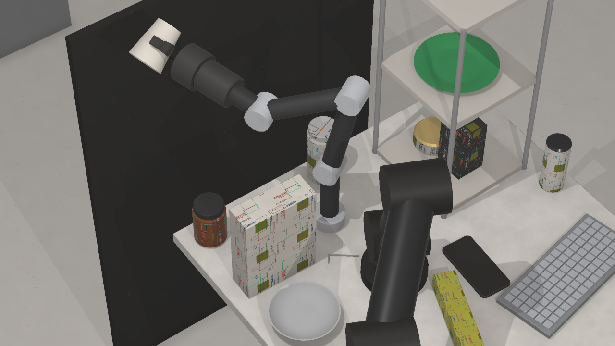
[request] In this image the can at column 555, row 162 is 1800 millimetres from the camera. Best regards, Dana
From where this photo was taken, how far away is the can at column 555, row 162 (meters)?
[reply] 1.8 meters
